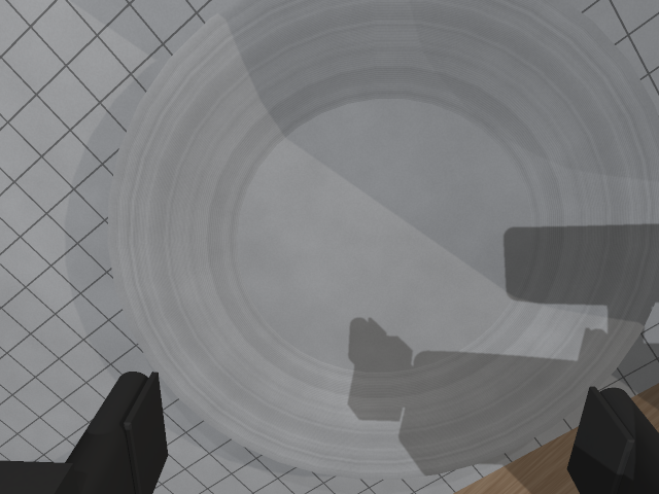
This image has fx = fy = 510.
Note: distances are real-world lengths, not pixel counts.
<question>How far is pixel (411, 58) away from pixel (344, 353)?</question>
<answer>about 14 cm</answer>
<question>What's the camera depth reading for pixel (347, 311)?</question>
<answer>about 24.5 cm</answer>
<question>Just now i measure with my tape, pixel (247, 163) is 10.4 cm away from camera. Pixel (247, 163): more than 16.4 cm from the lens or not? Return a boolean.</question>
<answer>false</answer>
